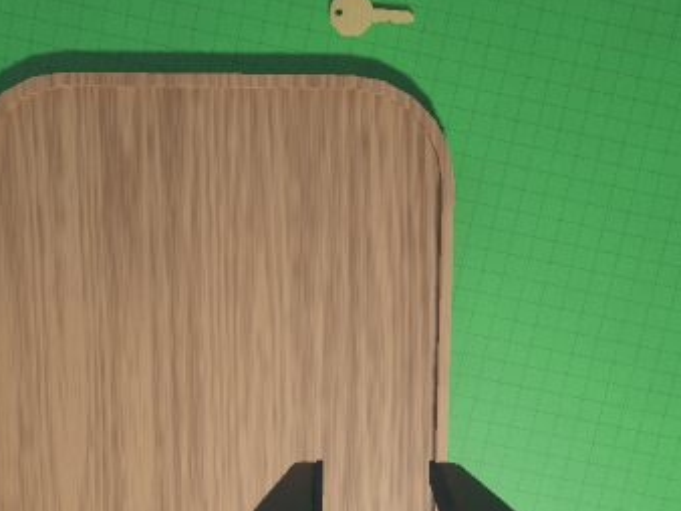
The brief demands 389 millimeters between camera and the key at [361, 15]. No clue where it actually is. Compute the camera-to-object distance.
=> 320 millimeters
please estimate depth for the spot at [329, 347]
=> 342 millimeters
